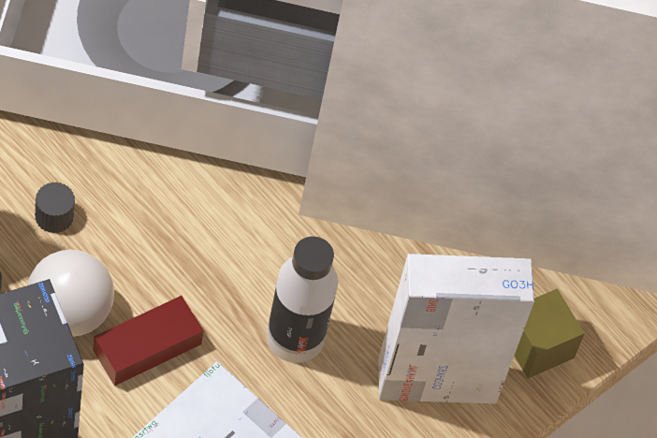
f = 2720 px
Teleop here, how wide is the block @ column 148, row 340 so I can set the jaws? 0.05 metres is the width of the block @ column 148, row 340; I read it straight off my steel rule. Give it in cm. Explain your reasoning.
Actual span = 5.0 cm (your figure)
No estimate is needed, so the answer is 5.0 cm.
